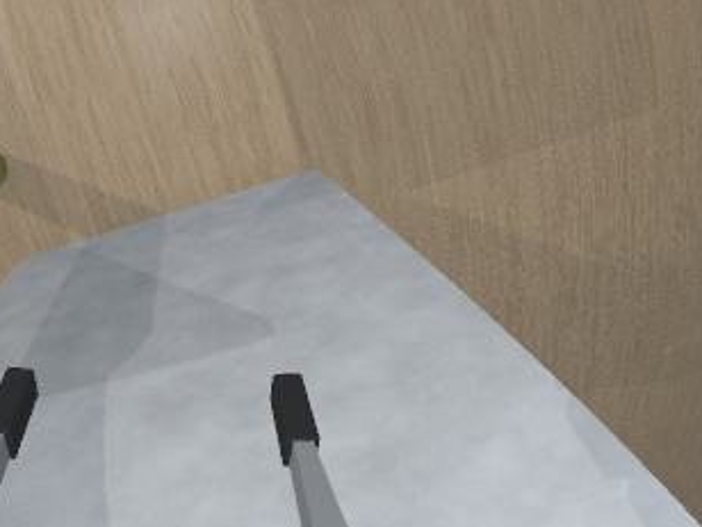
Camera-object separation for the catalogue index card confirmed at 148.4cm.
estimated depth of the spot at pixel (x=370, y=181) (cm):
107.8
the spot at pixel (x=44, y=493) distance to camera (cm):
33.2
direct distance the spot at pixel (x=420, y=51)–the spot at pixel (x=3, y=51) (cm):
81.9
